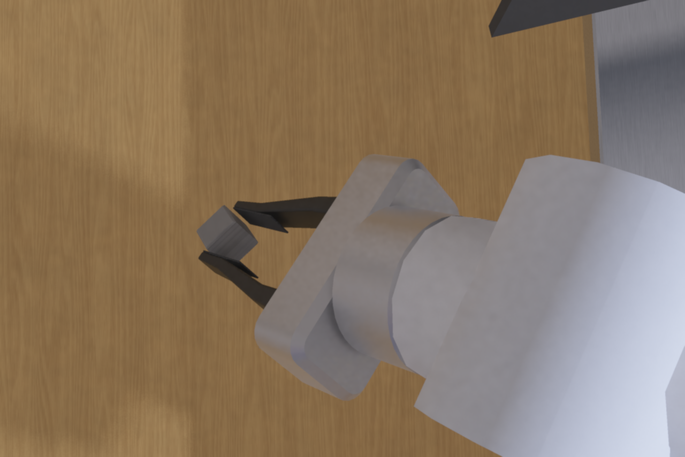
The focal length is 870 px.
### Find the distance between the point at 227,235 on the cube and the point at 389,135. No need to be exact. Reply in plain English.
Straight line: 85 cm.

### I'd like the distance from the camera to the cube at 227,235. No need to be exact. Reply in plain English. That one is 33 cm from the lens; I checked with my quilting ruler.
The answer is 33 cm.

